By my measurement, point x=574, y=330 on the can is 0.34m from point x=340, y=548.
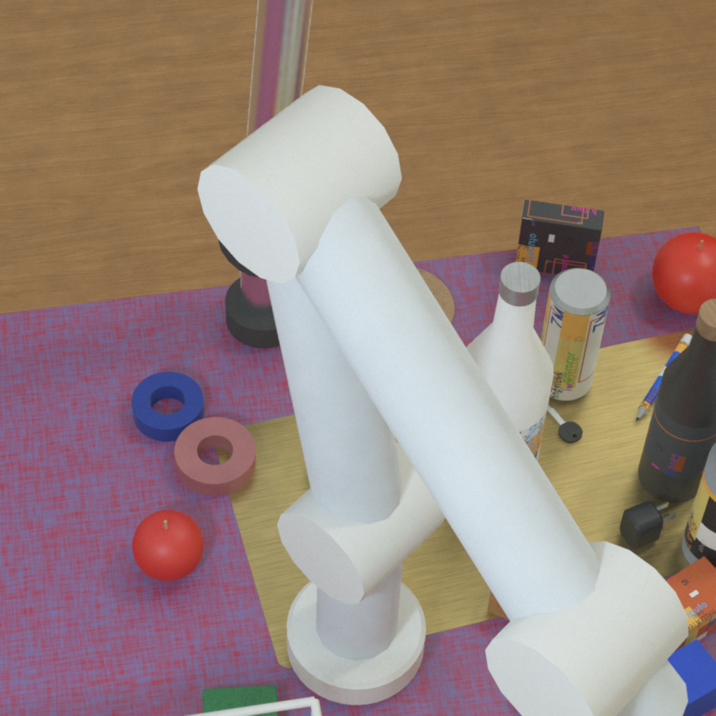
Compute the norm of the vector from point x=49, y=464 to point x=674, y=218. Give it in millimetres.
~1507 millimetres
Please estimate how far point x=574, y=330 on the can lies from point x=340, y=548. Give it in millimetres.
340 millimetres
